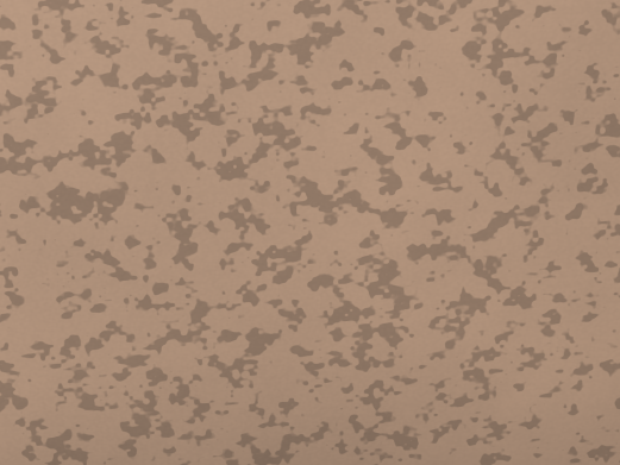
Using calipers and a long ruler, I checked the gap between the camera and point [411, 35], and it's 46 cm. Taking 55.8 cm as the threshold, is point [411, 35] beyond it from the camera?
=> no
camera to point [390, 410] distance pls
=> 49.8 cm from the camera.
